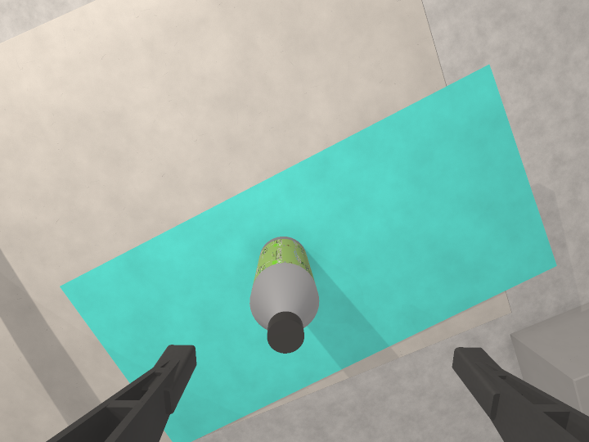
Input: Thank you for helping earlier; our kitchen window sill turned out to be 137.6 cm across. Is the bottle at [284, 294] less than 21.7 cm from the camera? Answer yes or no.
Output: No
